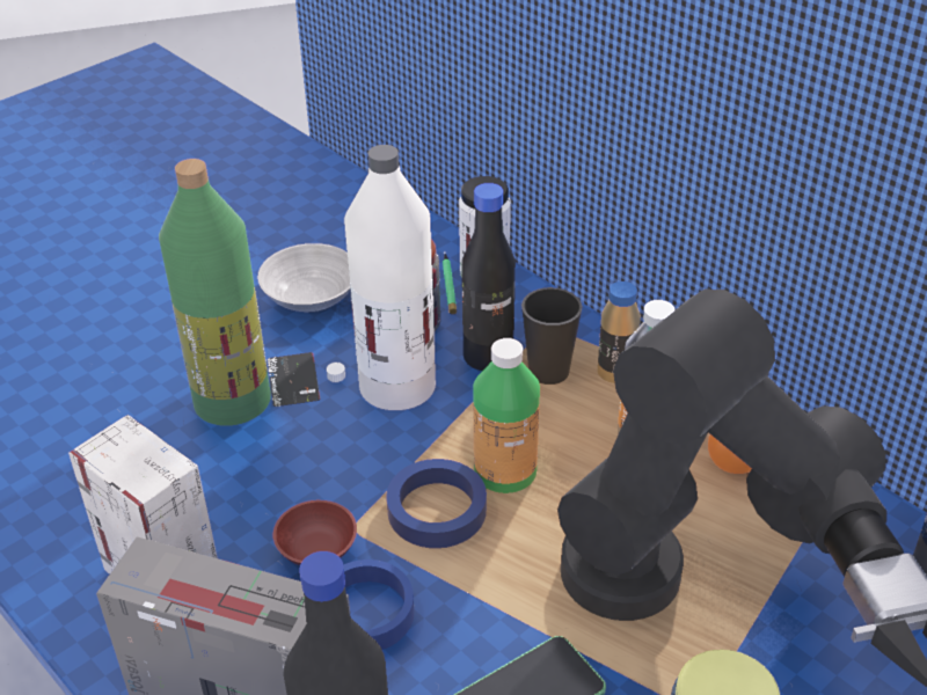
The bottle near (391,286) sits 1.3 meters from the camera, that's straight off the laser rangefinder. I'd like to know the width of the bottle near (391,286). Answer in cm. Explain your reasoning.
Distance = 130.0 cm (given)
Edge pixels: (350, 279), (431, 275)
Apparent span = √((431 - 350)² + (279 - 275)²) = 81 px
Focal length ≈ 1250 px
Actual span = distance × apparent span / focal length = 130.0 × 81 / 1250 = 8.4 cm
